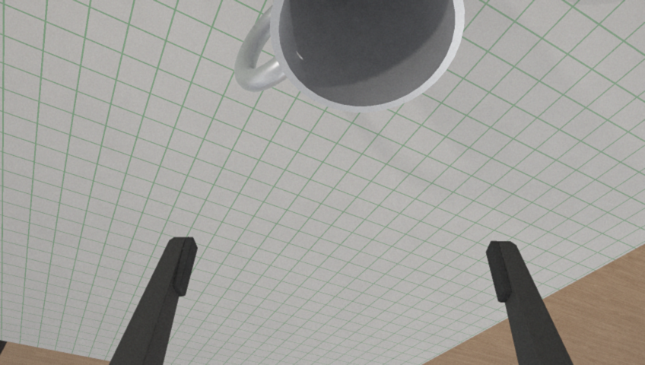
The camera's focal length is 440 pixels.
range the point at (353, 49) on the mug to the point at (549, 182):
0.225 m
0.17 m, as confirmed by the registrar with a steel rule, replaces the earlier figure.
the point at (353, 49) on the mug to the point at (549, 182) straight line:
0.17 m
